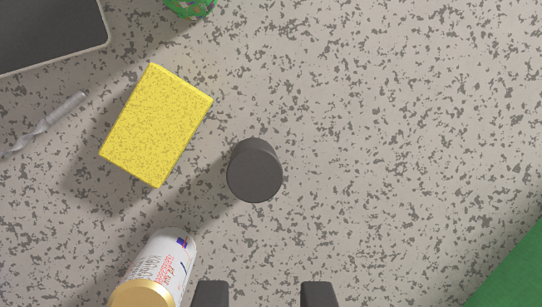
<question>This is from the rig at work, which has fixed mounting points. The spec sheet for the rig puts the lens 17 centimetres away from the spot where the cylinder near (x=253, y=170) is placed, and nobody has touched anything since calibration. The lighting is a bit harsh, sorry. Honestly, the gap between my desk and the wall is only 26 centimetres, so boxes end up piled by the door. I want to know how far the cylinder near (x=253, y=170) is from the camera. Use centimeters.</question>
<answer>17 centimetres.</answer>
